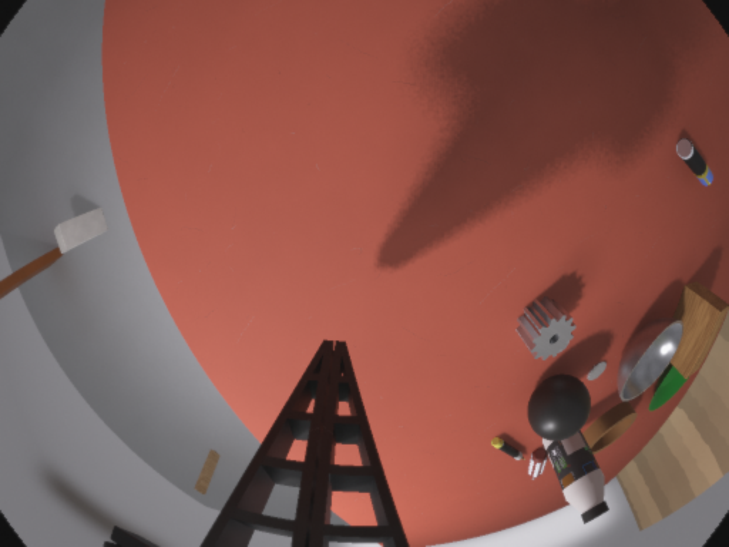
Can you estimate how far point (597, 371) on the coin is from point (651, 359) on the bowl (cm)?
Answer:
9cm
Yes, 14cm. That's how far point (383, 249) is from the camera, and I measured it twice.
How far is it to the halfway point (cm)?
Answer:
7cm
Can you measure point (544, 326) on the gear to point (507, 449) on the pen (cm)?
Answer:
18cm
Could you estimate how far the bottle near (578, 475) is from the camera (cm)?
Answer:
16cm
